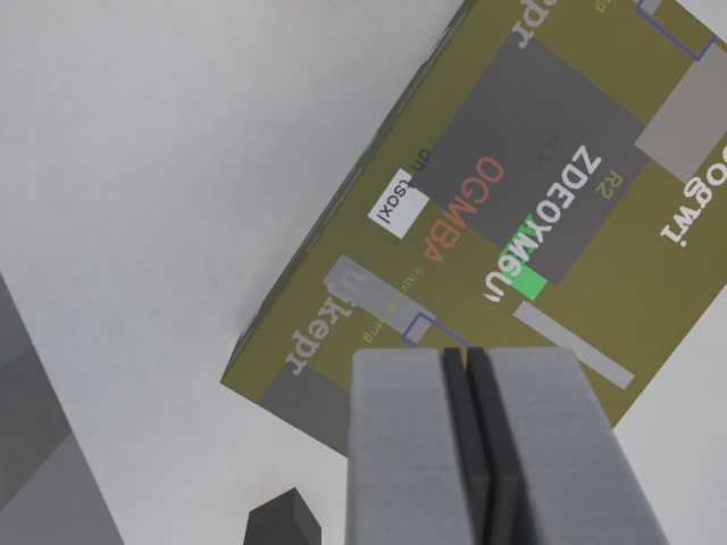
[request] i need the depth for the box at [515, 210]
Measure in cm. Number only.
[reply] 25.3
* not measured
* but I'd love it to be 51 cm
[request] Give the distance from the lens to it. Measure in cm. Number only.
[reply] 25.3
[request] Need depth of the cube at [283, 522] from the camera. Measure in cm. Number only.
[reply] 31.5
